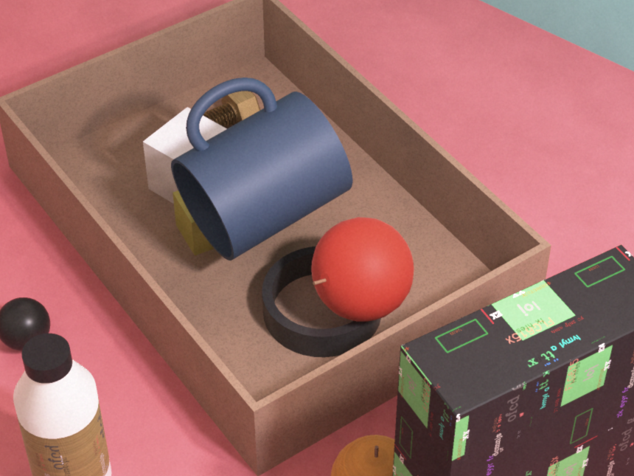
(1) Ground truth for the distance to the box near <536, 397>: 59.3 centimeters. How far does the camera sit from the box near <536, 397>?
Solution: 59.3 centimeters.
